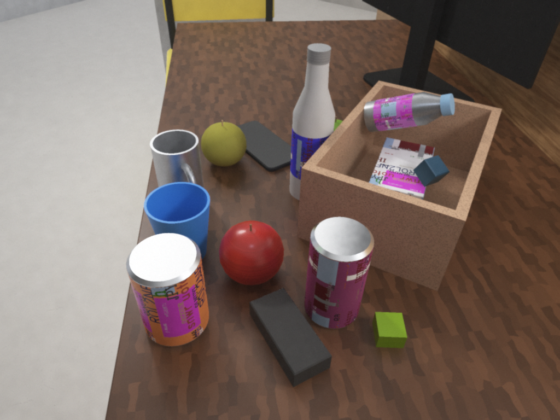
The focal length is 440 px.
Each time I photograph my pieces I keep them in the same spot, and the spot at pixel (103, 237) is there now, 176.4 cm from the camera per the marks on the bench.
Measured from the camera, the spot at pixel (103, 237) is 176.4 cm away.
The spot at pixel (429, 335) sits 56.7 cm from the camera.
